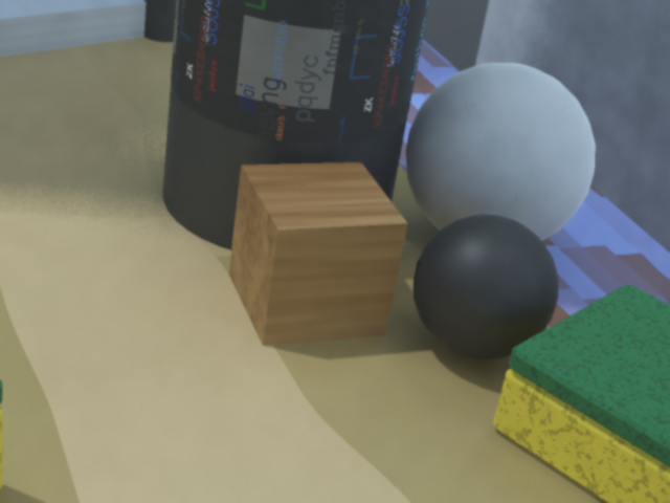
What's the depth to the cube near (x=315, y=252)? ~30.1 centimetres
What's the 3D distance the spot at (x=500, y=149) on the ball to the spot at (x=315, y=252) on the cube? ~7.2 centimetres
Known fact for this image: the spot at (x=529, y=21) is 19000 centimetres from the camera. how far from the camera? 19000 centimetres can't be right. It looks like about 95.2 centimetres.
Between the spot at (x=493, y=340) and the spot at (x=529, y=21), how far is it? ~69.5 centimetres
